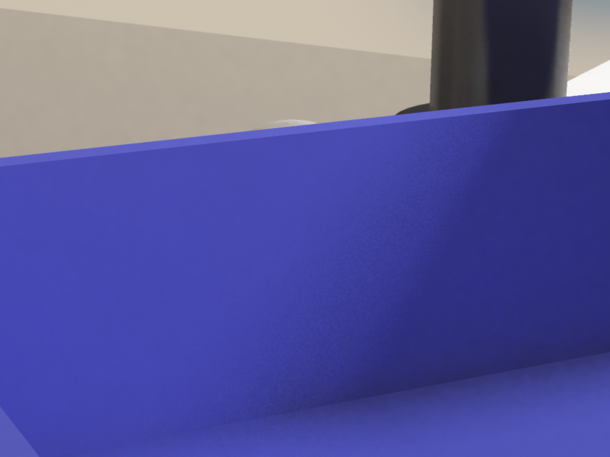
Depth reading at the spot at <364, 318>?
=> The distance between the lens and the spot at <364, 318> is 41 centimeters.
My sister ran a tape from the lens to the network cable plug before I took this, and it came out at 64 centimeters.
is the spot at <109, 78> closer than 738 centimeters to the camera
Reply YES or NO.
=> YES
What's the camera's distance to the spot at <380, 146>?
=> Along the camera's viewing axis, the spot at <380, 146> is 40 centimeters out.
